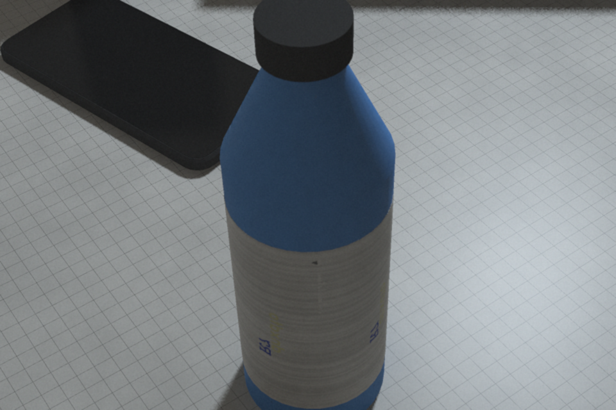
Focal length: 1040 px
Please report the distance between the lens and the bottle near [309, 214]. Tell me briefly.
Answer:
Depth: 32.8 centimeters.
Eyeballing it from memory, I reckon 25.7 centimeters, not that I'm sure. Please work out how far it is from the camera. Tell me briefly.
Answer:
It's about 32.8 centimeters away.
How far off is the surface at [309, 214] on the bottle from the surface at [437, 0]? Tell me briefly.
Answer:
It comes to 32.8 centimeters.
